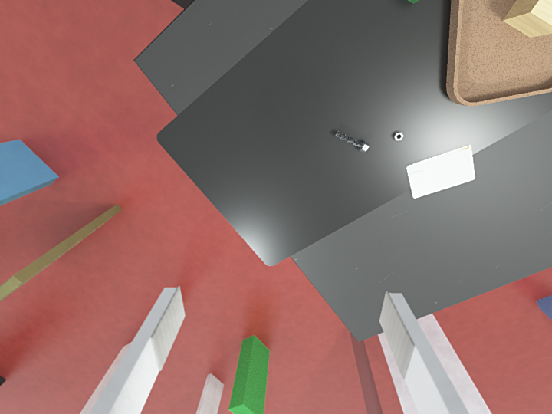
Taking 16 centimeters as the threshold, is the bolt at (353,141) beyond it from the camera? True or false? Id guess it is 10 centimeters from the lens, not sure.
True
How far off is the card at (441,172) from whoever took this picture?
Approx. 39 centimeters
